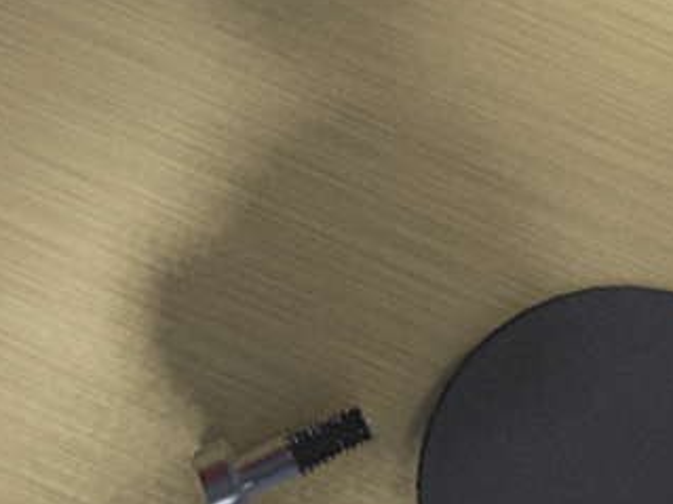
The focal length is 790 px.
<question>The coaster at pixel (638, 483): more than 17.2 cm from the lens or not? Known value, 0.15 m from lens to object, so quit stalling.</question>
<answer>No</answer>
